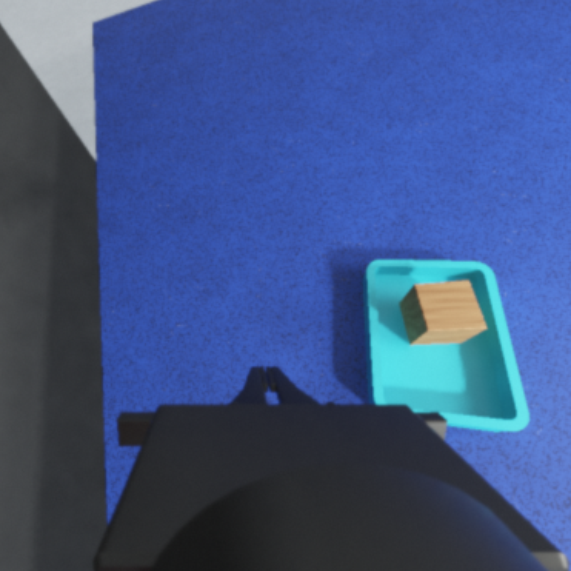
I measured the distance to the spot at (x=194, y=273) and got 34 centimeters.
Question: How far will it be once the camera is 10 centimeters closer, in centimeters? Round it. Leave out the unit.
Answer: 24

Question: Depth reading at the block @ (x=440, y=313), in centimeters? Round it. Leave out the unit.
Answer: 27

